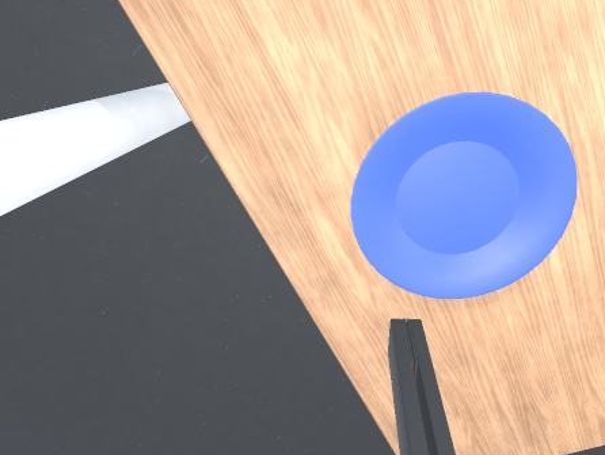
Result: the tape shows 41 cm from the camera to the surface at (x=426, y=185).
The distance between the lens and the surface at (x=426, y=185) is 41 cm.
